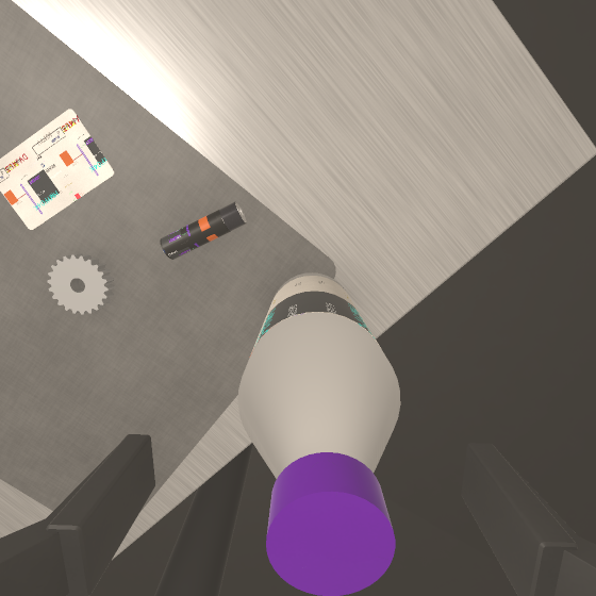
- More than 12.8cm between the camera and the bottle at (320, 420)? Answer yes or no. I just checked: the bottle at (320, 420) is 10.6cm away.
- No.
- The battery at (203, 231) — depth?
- Approx. 26.3cm.
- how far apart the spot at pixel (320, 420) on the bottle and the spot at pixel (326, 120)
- Approx. 23.7cm.
